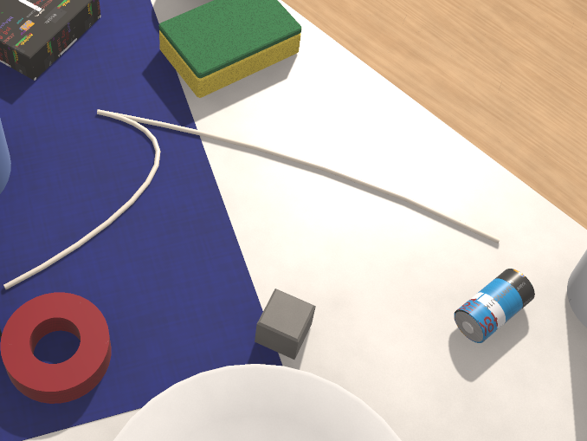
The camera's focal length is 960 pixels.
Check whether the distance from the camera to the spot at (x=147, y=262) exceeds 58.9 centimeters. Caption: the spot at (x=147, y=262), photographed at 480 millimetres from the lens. no
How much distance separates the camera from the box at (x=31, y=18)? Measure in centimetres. 53.6 centimeters
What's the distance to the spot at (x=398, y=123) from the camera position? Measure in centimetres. 54.3 centimeters
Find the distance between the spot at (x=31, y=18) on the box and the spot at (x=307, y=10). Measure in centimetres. 73.2 centimeters
